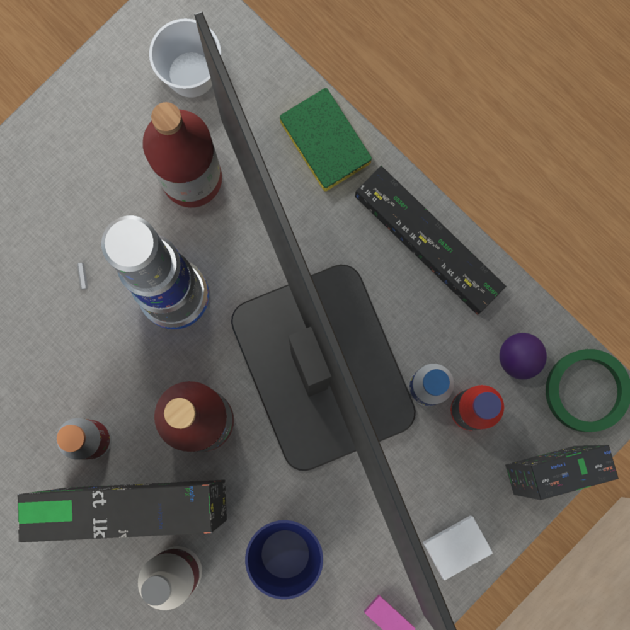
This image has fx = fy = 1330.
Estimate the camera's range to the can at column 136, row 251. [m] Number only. 1.24
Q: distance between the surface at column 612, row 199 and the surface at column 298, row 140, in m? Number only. 1.13
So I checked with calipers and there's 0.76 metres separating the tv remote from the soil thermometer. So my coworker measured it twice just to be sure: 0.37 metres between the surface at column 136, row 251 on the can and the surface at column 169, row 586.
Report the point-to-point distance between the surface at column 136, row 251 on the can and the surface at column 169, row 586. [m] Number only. 0.37
